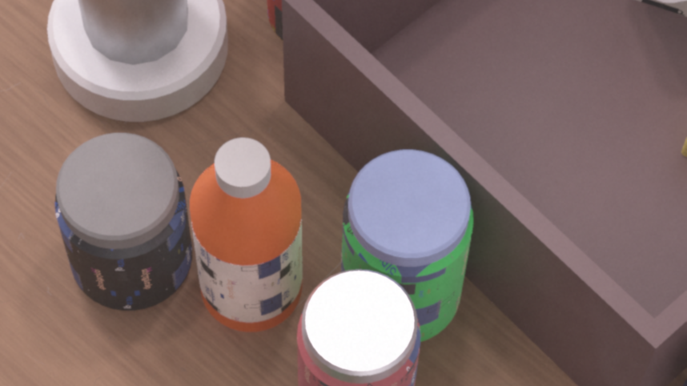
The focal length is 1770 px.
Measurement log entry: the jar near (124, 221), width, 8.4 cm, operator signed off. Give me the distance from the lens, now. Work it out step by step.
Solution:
True size = 8.4 cm (given)
Edge pixels: (61, 232), (186, 211)
Size in pixels = sqrt((186 - 61)^2 + (232 - 211)^2) = 127 px
Distance from the camera = focal length * true size / size in pixels = 1770 * 8.4 / 127 = 117.1 cm
